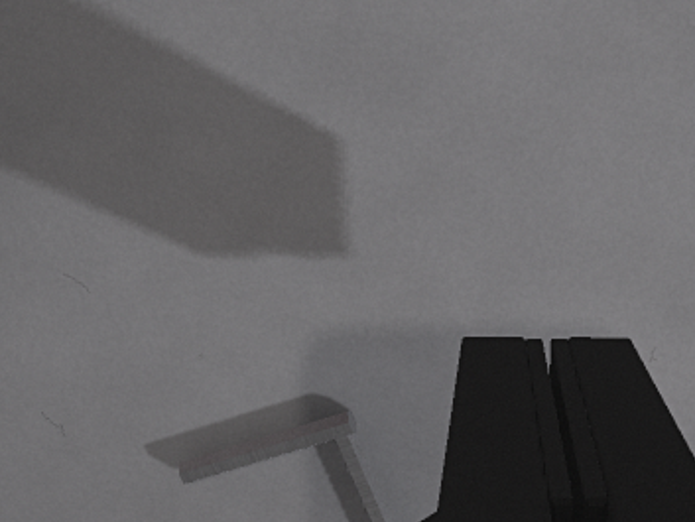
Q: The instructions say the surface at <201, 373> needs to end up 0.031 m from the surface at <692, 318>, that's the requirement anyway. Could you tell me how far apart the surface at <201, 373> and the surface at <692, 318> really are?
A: 0.076 m.
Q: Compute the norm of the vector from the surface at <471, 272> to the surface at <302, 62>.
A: 0.039 m.
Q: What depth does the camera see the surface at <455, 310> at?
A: 0.126 m.
